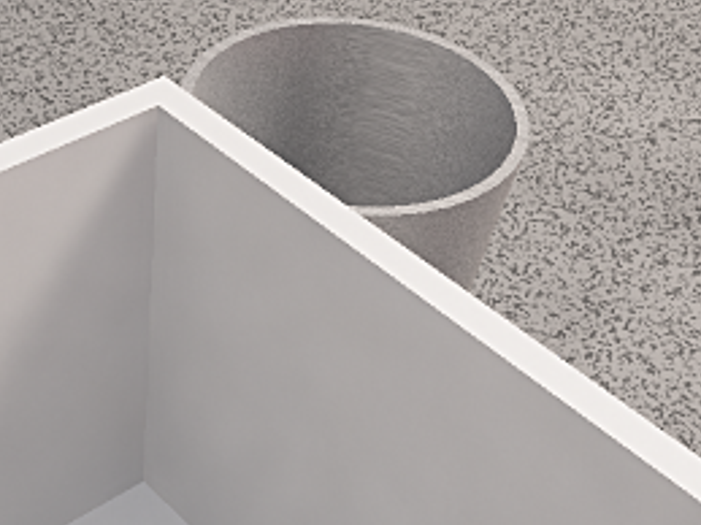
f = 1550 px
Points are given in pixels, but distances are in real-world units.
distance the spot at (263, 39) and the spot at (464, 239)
approximately 7.8 cm
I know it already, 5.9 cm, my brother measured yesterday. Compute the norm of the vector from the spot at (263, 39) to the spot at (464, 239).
5.9 cm
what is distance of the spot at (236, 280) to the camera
approximately 25 cm
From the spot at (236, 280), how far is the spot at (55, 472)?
approximately 5.9 cm
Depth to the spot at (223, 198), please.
approximately 24.4 cm
